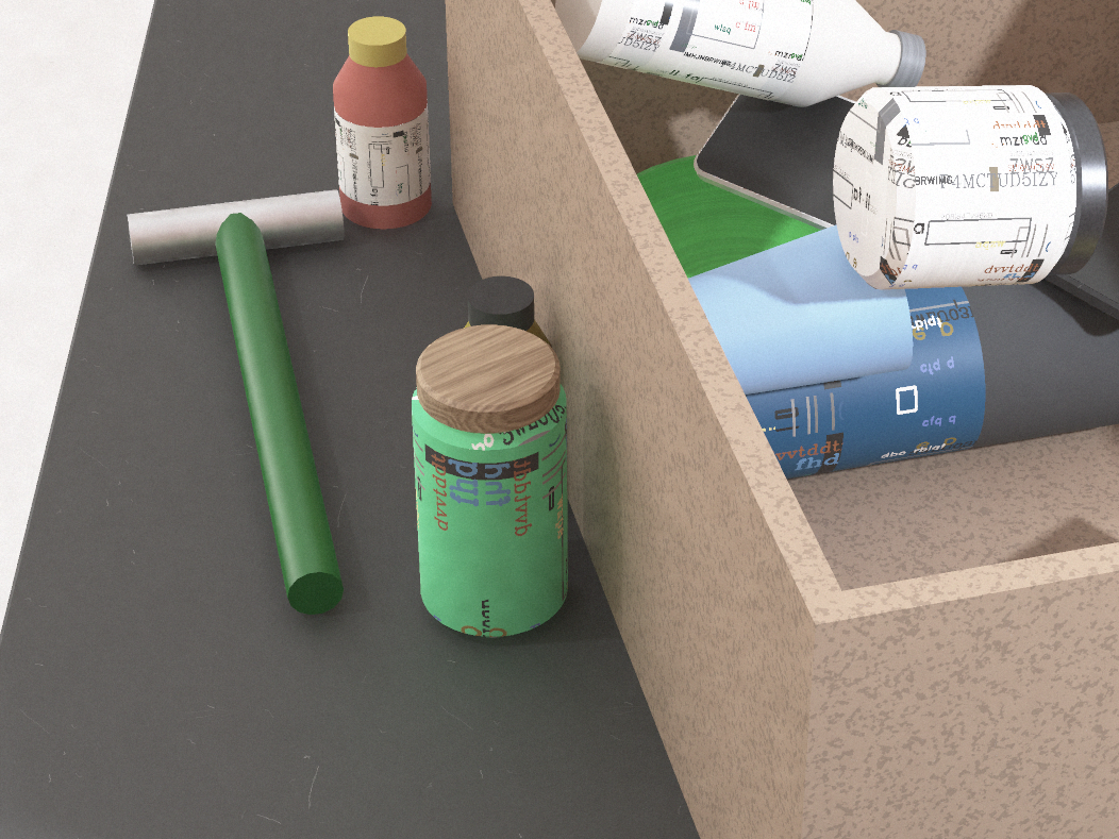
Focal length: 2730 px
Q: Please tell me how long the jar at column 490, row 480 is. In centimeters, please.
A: 14 cm.
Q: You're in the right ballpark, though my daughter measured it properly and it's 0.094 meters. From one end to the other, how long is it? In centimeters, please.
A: It's 9.4 cm long.
